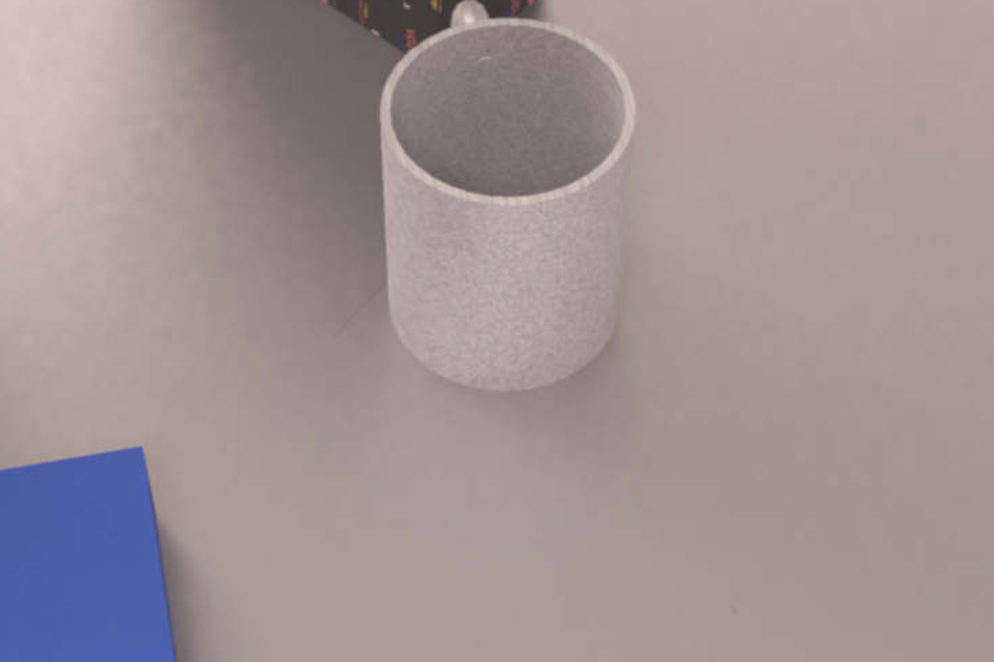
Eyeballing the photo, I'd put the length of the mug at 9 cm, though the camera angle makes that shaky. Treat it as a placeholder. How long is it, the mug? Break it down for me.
Depth: about 71.3 cm
Edge pixels: (484, 389), (515, 19)
Apparent span = sqrt((515 - 484)^2 + (389 - 19)^2) = 371 px
Focal length: about 2250 px
True span = depth * apparent span / focal length = 71.3 * 371 / 2250 = 11.8 cm
